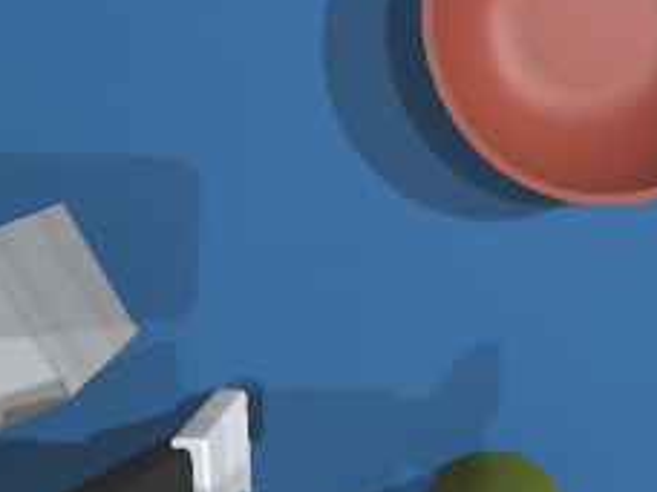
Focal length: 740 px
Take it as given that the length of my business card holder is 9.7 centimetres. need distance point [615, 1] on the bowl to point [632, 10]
0.6 centimetres.
